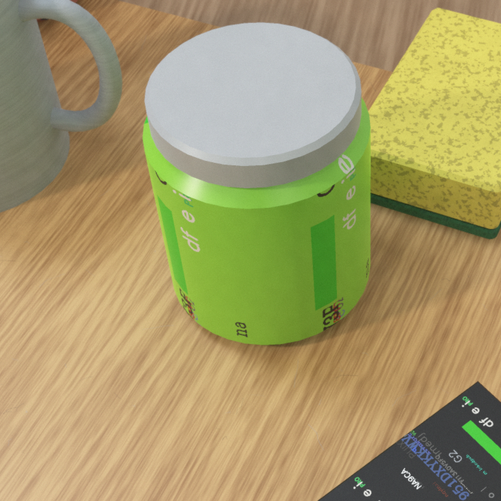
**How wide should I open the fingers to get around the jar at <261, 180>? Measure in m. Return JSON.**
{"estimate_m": 0.083}

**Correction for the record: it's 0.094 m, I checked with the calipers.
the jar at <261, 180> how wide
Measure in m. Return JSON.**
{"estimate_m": 0.094}

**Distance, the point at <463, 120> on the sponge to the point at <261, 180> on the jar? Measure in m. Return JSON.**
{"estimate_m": 0.166}

